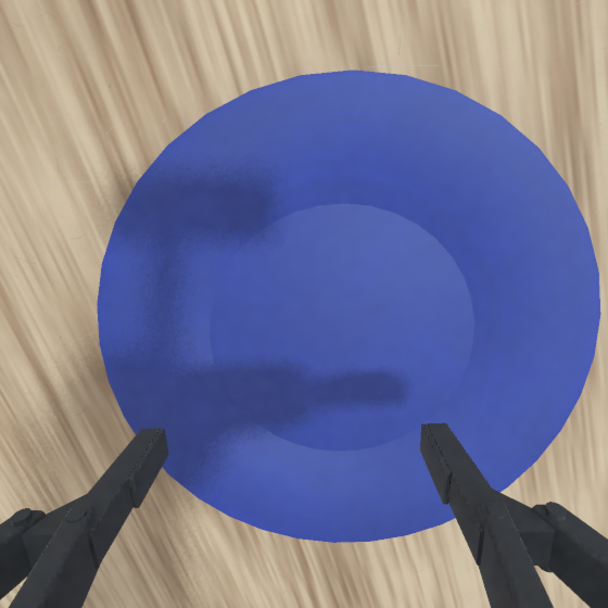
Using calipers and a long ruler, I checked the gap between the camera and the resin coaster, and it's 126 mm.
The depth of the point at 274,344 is 185 mm.
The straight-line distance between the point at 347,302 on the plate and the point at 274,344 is 43 mm.
